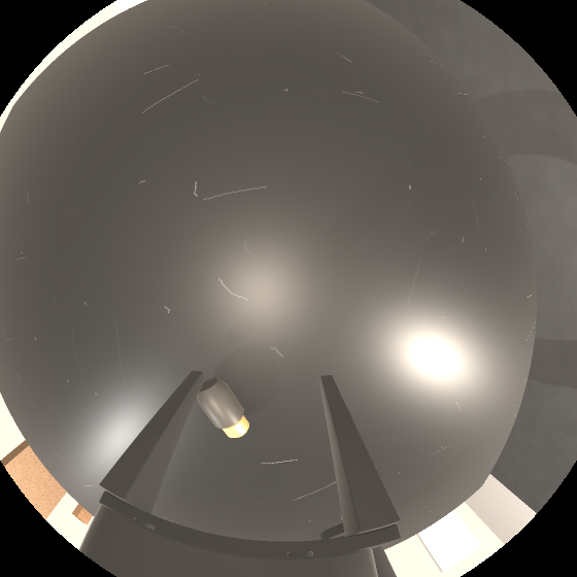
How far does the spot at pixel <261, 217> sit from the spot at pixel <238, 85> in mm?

126

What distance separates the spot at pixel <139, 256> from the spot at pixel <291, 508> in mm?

283

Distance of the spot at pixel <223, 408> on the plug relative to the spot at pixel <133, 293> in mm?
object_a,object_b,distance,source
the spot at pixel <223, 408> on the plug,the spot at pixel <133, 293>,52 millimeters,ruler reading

52

